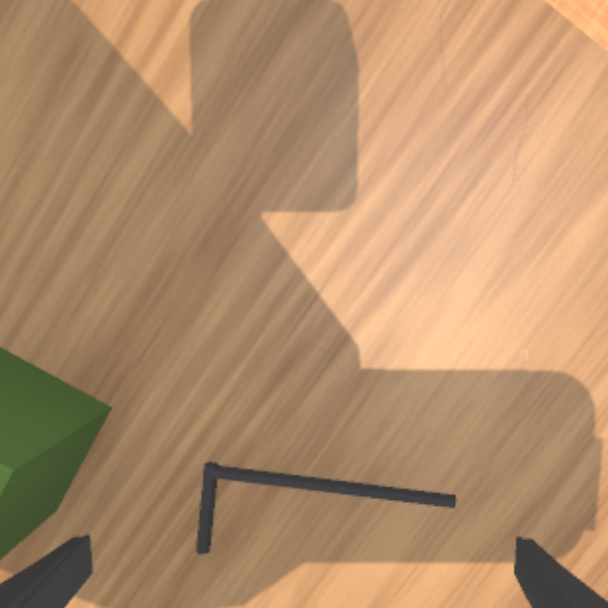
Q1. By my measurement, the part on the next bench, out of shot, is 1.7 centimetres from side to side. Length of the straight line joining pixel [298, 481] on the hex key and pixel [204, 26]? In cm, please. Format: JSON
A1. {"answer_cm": 11.7}

